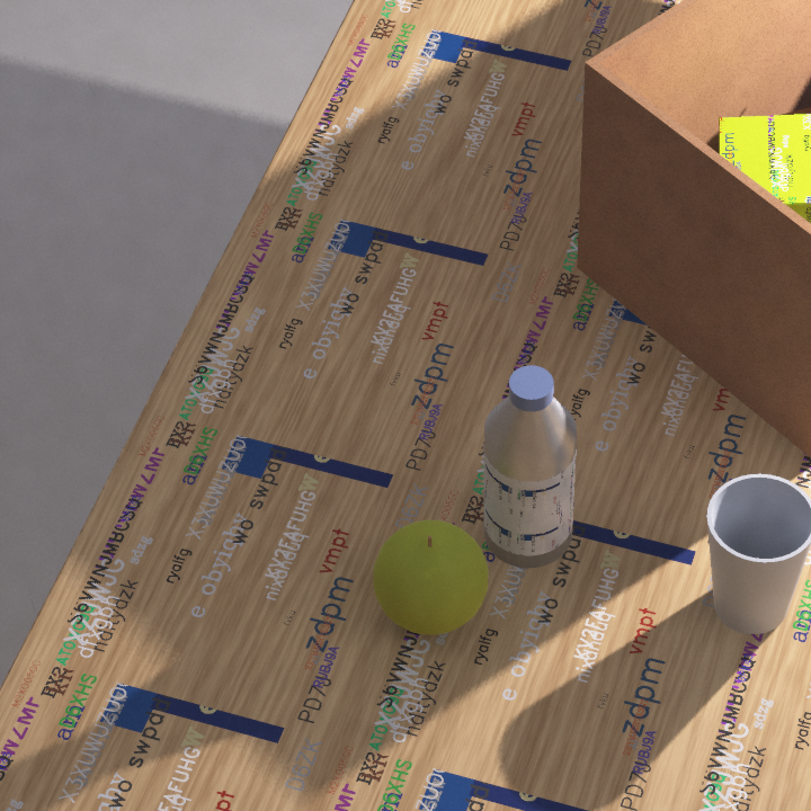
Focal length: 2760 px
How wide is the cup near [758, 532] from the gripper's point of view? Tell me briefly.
Maybe 0.2 feet.
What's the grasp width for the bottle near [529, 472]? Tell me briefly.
0.2 feet
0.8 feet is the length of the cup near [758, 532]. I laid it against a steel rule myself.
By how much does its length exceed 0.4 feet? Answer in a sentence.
Going by the figure you gave, it's 0.4 feet.
